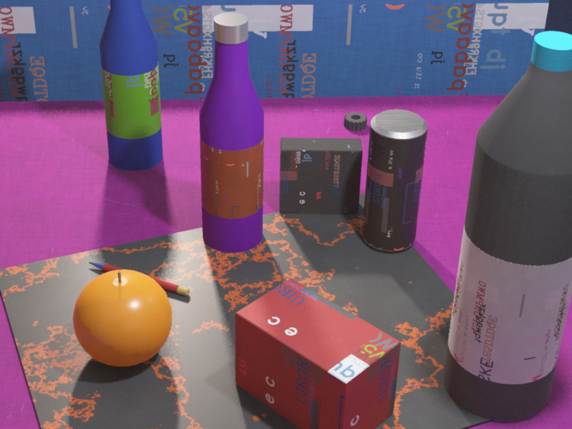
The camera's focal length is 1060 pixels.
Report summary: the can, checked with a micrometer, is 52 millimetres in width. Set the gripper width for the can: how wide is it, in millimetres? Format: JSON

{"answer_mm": 52}

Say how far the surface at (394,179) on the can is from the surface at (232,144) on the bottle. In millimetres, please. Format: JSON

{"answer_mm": 156}

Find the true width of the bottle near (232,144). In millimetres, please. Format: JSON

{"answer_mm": 59}

